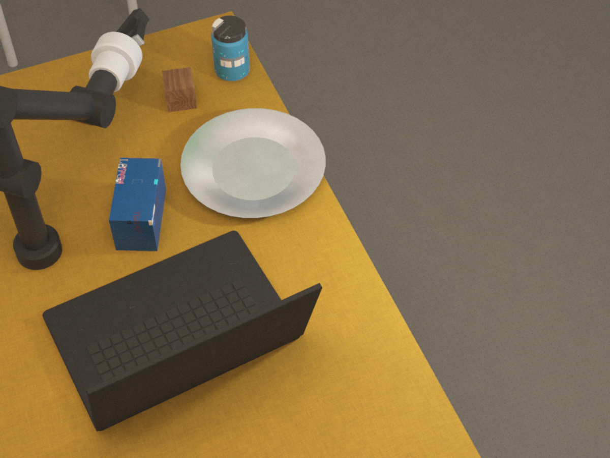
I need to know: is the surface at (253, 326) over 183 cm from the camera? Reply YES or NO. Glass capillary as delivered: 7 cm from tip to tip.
NO.

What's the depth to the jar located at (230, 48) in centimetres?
Approximately 192 cm.

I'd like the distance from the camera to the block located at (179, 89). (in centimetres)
Approximately 190 cm.

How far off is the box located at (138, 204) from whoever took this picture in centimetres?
Approximately 171 cm.

